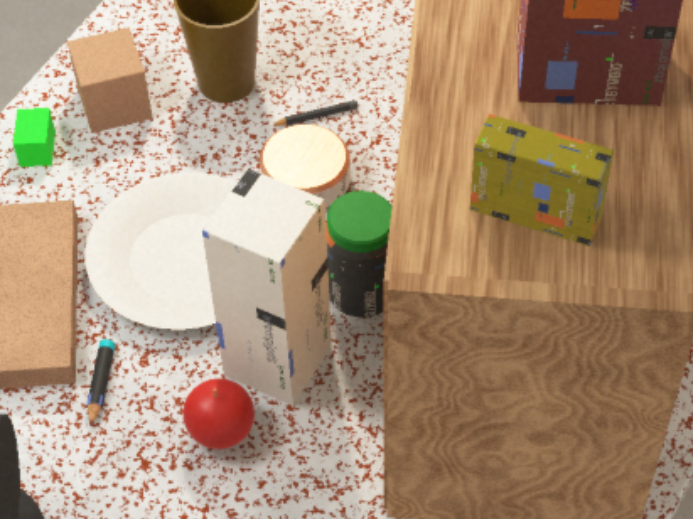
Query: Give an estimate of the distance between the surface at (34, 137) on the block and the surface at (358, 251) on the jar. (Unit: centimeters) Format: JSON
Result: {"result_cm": 36.3}
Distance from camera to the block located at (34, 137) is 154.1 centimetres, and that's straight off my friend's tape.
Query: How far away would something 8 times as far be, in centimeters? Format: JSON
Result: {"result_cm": 1232.8}
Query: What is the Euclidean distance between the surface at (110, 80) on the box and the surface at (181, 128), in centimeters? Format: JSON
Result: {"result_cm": 8.9}
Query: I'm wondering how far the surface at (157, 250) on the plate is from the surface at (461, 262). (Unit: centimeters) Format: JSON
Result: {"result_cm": 48.1}
